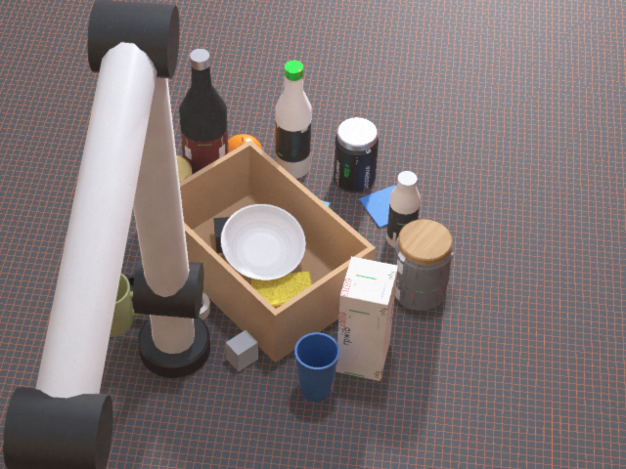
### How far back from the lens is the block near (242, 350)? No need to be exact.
202 centimetres

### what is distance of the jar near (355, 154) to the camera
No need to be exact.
222 centimetres

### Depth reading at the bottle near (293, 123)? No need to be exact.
221 centimetres

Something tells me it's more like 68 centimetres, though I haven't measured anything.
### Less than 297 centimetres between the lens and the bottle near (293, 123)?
yep

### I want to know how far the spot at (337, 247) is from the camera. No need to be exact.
214 centimetres

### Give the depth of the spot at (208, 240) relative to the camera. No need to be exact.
221 centimetres

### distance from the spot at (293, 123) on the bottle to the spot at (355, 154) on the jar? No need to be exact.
11 centimetres

